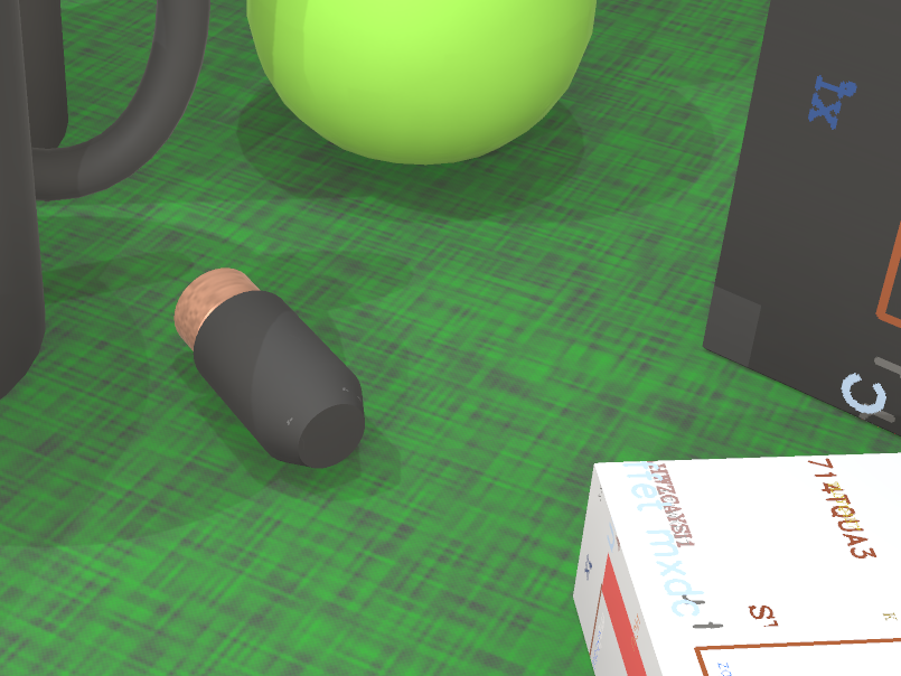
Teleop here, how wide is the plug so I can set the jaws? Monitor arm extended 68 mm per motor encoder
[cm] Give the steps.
Distance: about 30.8 cm
Edge pixels: (229, 407), (310, 330)
Size in pixels = sqrt((310 - 229)^2 + (407 - 330)^2) = 112 px
Focal length: about 1760 px
Actual size = distance * size in pixels / focal length = 30.8 * 112 / 1760 = 2.0 cm
